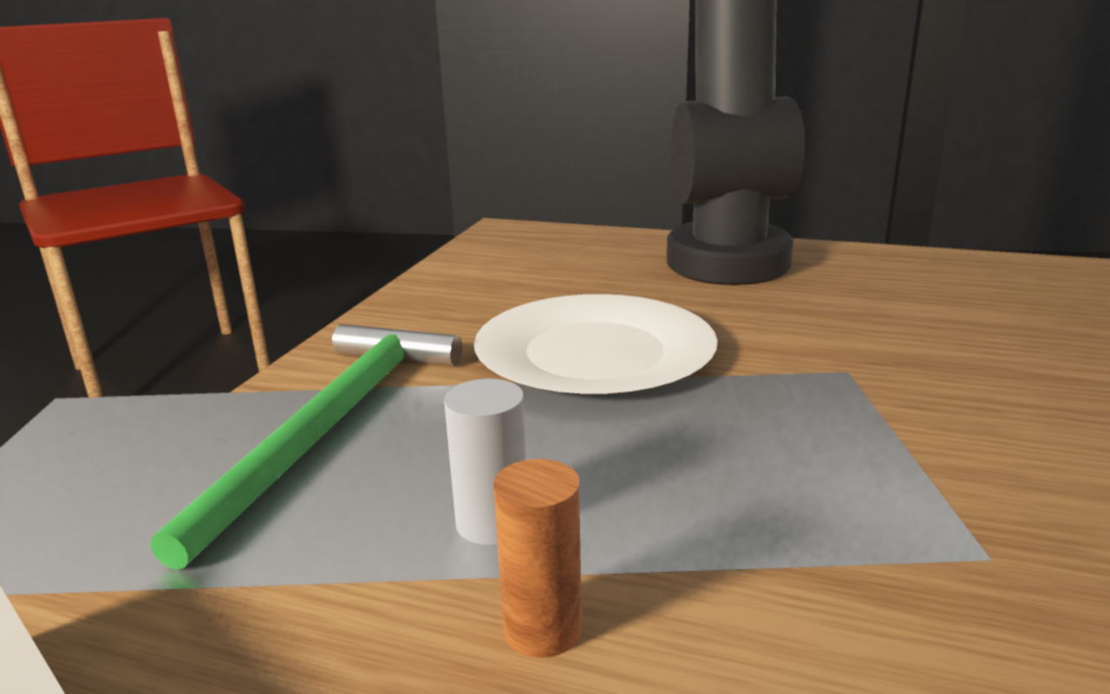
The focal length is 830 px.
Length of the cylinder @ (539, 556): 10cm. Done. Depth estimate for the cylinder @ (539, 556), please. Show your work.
True size ~ 10.0 cm (your figure)
Opposite edges: (535, 459), (541, 656)
Apparent size = sqrt((541 - 535)**2 + (656 - 459)**2) = 197 px
Distance = focal length * true size / apparent size = 830 * 10.0 / 197 = 42.1 cm
